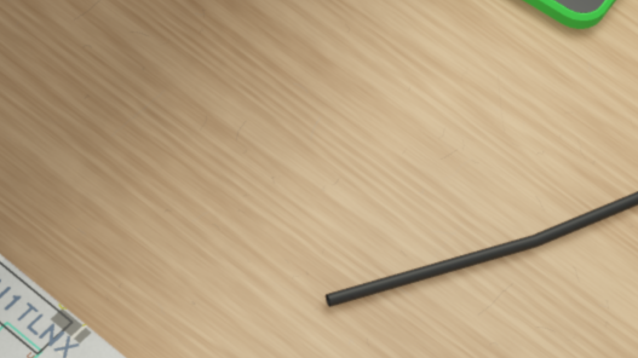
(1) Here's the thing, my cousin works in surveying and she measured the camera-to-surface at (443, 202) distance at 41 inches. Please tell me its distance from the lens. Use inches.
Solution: 41 inches
